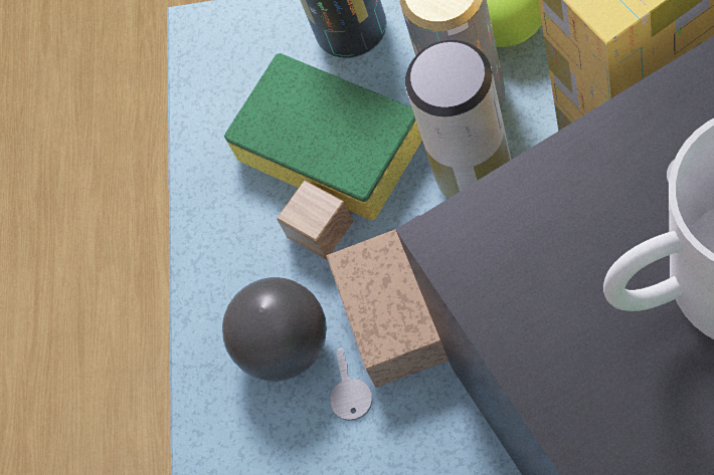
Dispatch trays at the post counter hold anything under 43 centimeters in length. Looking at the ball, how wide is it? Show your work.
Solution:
Distance ≈ 95.9 cm
Edge pixels: (237, 292), (310, 365)
Size in the image = √((310 - 237)² + (365 - 292)²) = 103 px
Focal length ≈ 1520 px
Physical size = distance · size in the image / focal length = 95.9 · 103 / 1520 = 6.5 cm
